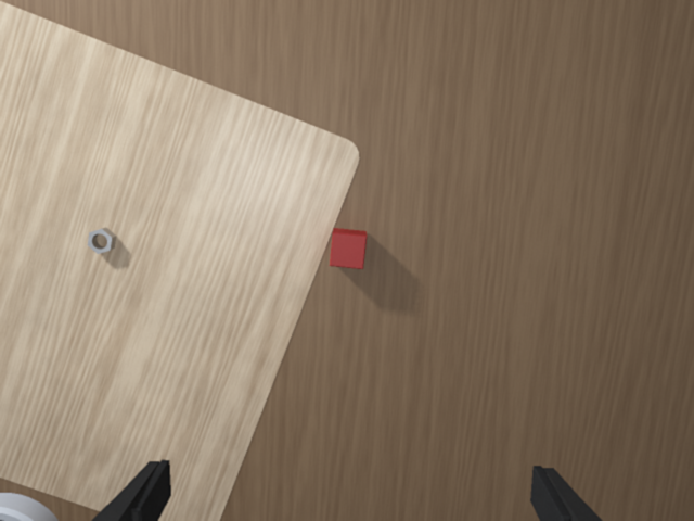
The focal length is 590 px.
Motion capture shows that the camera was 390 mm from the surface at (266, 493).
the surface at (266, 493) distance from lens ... 390 mm
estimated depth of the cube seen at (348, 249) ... 338 mm
